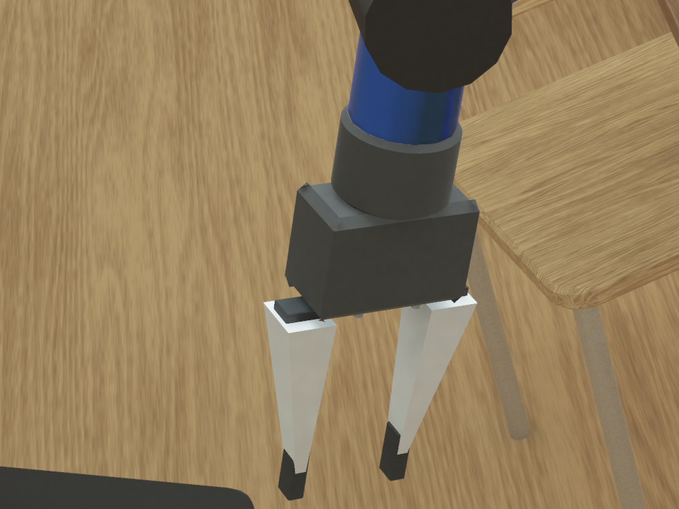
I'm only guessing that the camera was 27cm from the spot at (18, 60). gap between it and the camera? 433cm
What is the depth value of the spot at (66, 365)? 346cm
